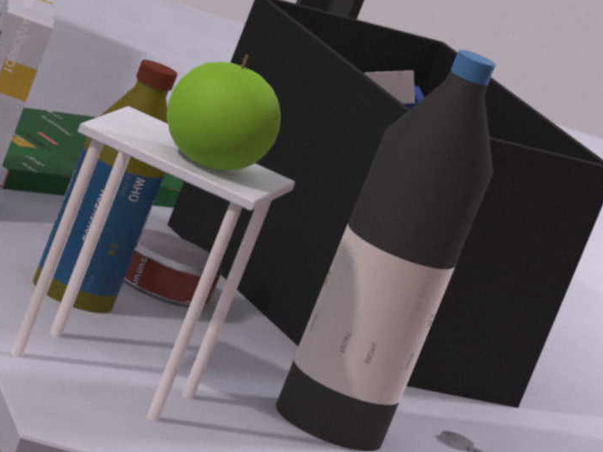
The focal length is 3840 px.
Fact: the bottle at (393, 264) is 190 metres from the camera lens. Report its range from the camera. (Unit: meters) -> I think there's been a mix-up: it looks like 2.89 metres, not 190 metres.
